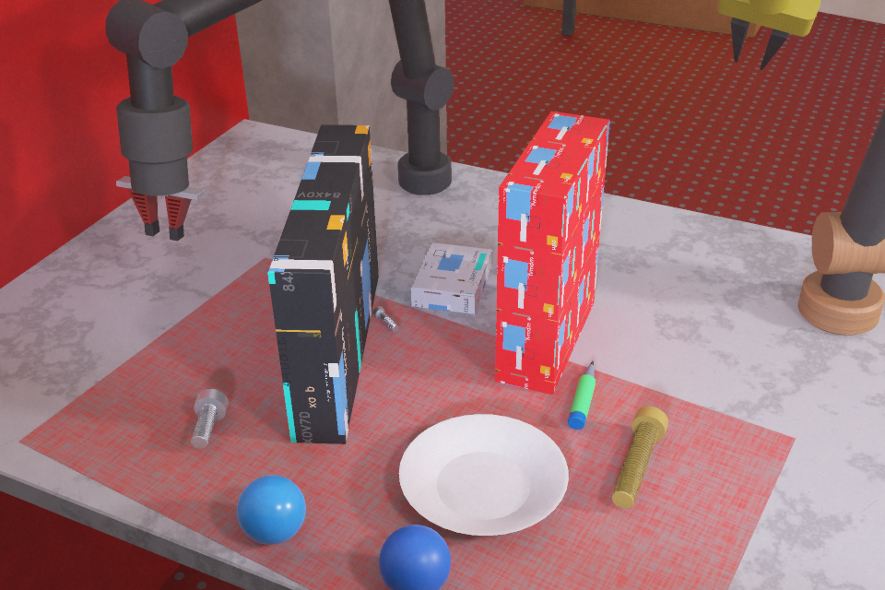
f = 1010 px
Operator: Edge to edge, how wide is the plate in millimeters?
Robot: 147 millimetres.
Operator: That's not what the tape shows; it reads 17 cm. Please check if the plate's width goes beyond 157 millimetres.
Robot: Yes.
